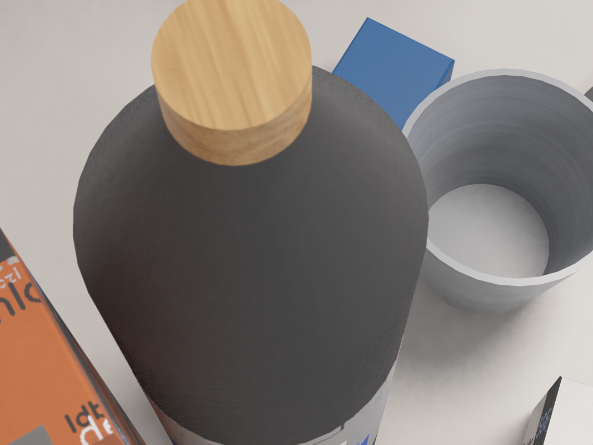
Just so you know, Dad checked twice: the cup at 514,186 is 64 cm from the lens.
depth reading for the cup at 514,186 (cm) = 64
